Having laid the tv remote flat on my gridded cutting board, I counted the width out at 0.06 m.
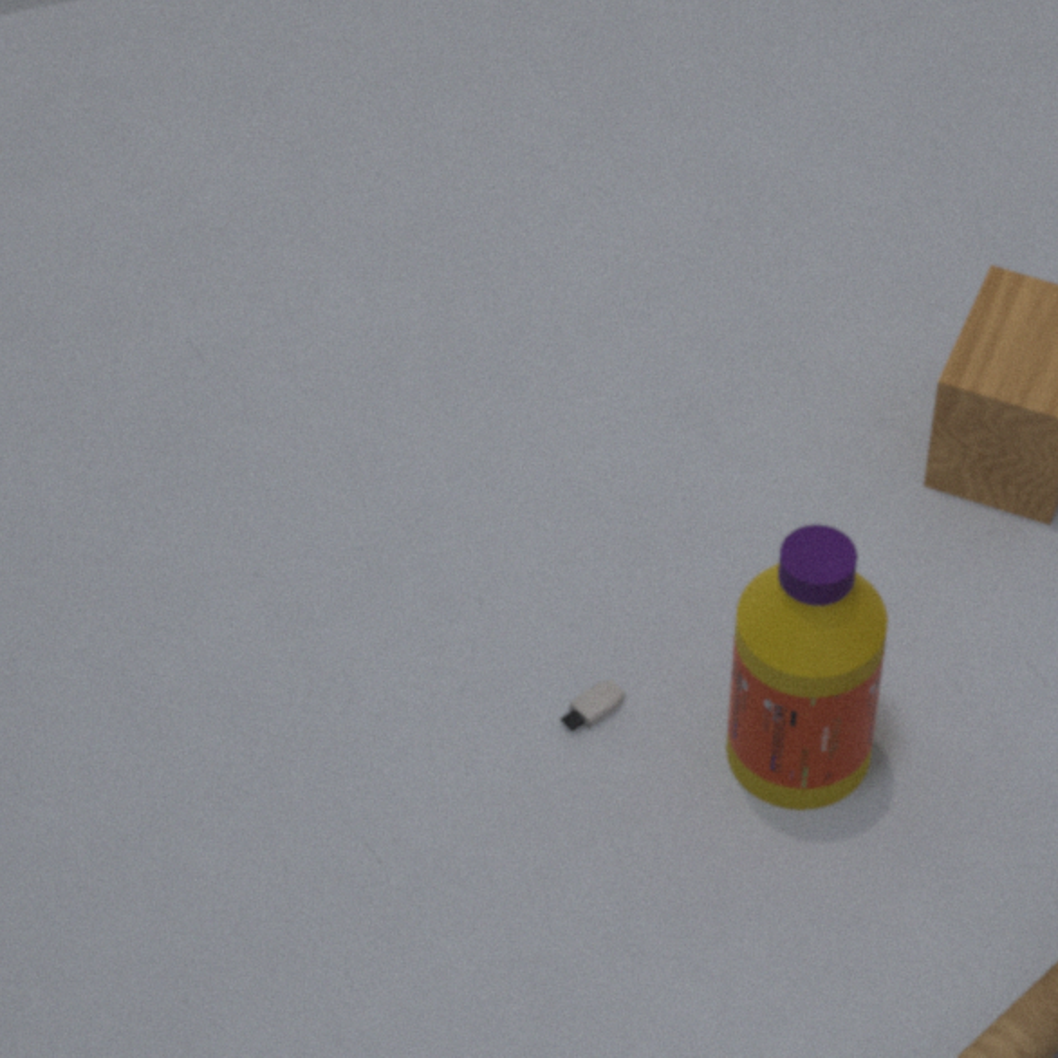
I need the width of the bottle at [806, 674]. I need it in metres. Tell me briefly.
0.06 m
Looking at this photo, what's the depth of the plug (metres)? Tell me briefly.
It's roughly 1.36 m from the lens.
